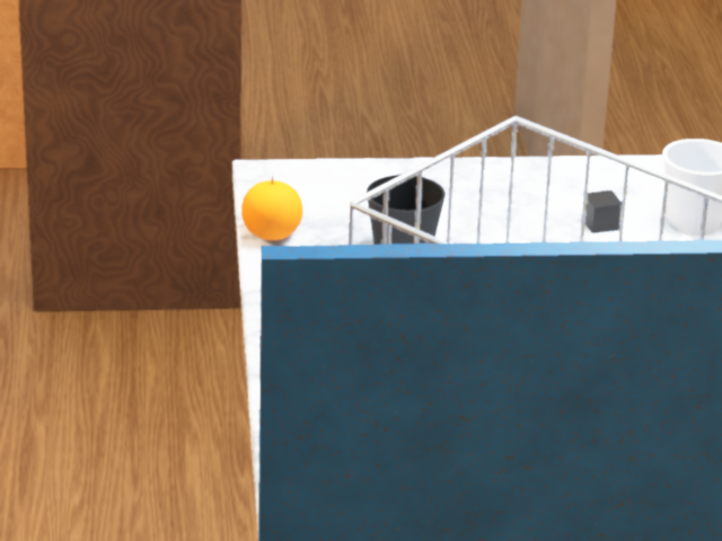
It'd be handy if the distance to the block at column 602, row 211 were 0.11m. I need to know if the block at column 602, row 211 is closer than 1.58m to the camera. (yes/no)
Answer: no
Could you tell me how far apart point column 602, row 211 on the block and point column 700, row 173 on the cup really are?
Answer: 0.11m
